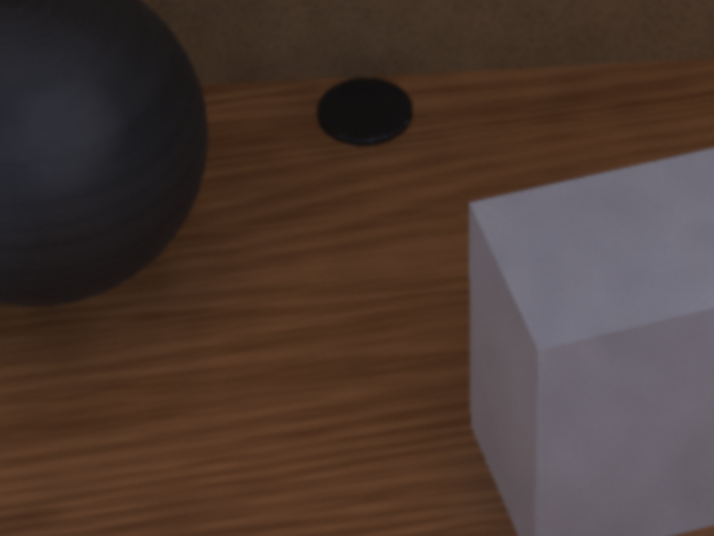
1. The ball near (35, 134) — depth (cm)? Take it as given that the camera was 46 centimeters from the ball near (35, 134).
46
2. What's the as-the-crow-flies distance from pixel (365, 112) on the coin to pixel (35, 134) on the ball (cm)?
10.2
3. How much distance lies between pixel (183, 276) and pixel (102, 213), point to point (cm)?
4.6
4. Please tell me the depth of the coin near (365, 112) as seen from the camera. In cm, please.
54.2
